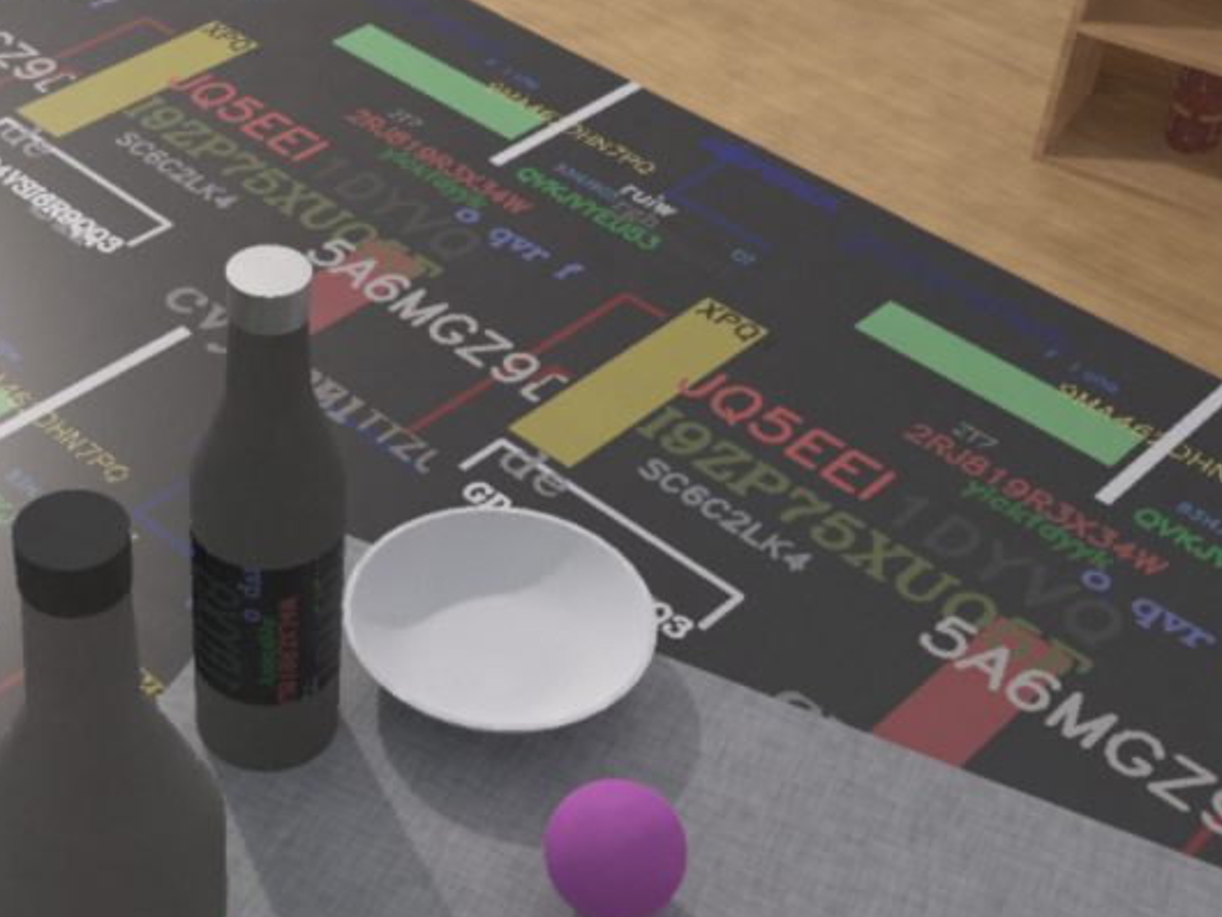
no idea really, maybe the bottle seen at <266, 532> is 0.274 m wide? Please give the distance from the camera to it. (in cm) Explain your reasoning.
Physical size ≈ 5.8 cm
Edges: (190, 508), (345, 508)
Size in pixels = 345 − 190 = 155 px
Focal length ≈ 2110 px
Distance from the camera = focal length × physical size ÷ size in pixels = 2110 × 5.8 ÷ 155 = 79.0 cm
